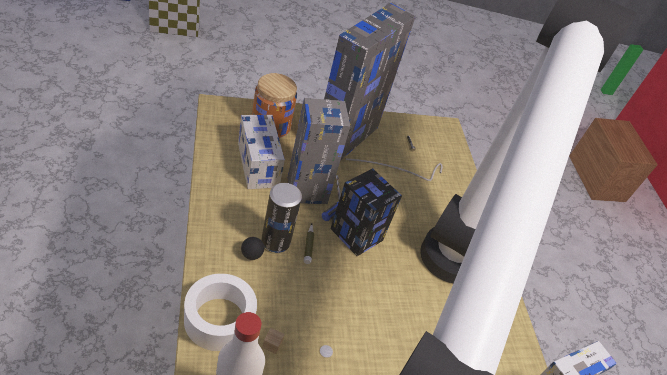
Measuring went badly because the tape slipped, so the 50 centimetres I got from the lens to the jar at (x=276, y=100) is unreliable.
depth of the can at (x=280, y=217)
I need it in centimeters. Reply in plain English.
Estimated at 97 centimetres.
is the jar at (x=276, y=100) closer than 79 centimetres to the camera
no
